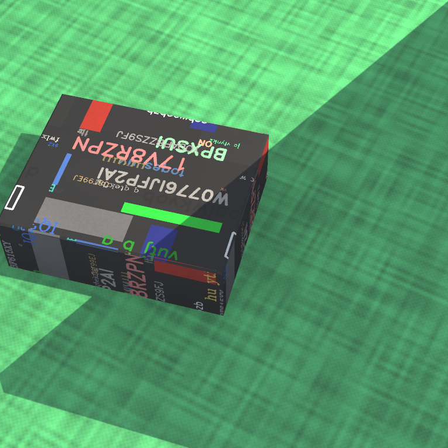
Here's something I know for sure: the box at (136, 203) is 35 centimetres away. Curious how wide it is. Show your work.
Distance ≈ 35.0 cm, as given
Opposite edges: (21, 173), (251, 226)
Span in pixels = sqrt((251 - 21)^2 + (226 - 173)^2) = 236 px
Focal length ≈ 970 px
True span = distance * span in pixels / focal length = 35.0 * 236 / 970 = 8.5 cm
